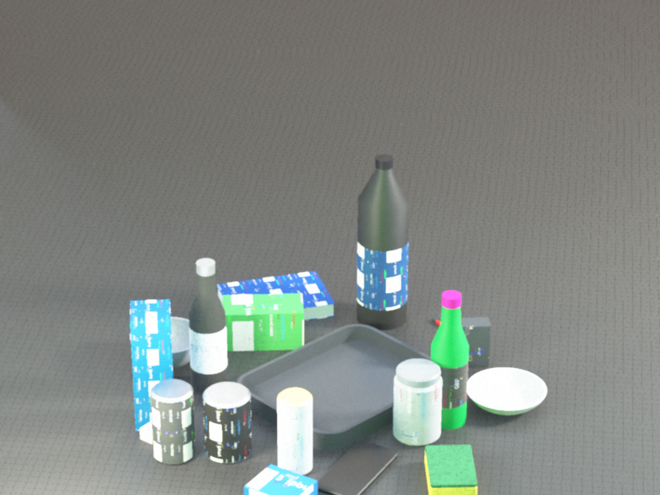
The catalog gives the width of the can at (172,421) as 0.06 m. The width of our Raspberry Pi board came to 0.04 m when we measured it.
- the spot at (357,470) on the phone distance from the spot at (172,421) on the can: 0.28 m
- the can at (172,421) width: 0.06 m
